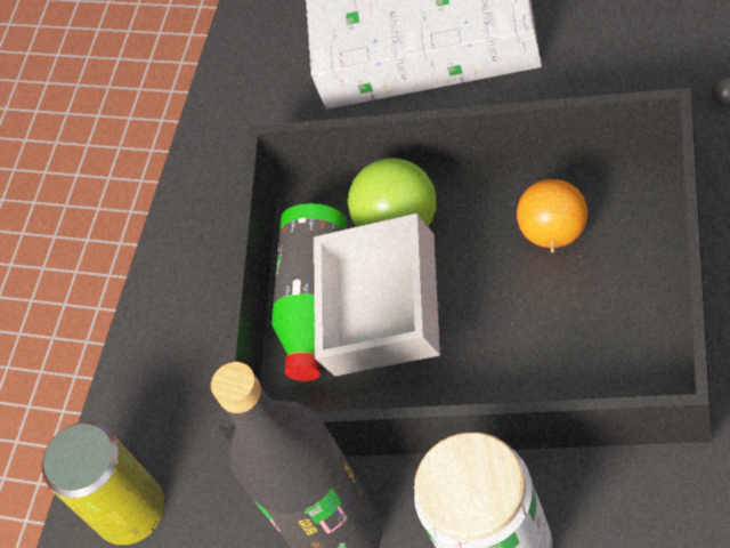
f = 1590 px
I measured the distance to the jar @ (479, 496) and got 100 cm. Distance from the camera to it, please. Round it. 100 cm.
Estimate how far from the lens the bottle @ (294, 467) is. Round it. Depth: 98 cm.
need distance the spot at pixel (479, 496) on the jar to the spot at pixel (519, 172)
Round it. I get 34 cm.
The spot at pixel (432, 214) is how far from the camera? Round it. It's 122 cm away.
